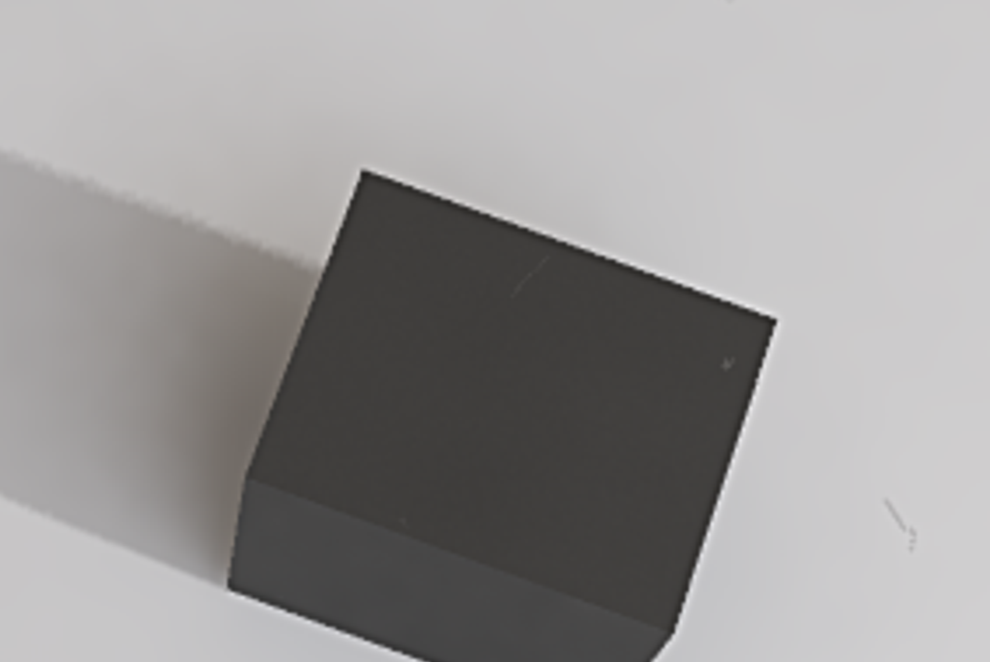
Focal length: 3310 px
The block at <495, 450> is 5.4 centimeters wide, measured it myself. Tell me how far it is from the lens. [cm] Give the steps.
Actual span = 5.4 cm (from the question)
Opposite edges: (285, 376), (706, 529)
Span in pixels = √((706 − 285)² + (529 − 376)²) = 448 px
Depth = focal length × actual span ÷ span in pixels = 3310 × 5.4 ÷ 448 = 39.9 cm
